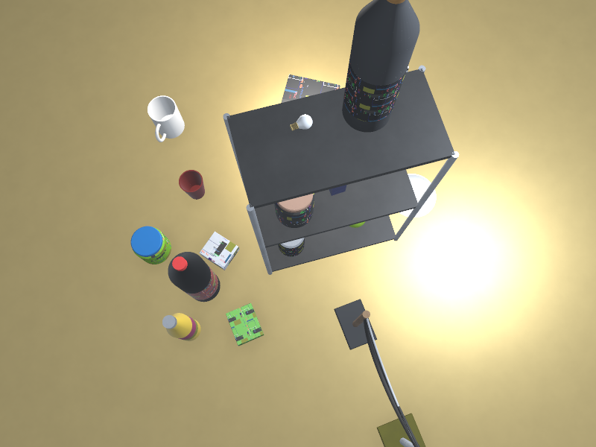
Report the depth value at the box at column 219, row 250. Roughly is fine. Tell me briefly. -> 143 centimetres.
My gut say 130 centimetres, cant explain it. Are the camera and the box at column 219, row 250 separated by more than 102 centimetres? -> yes
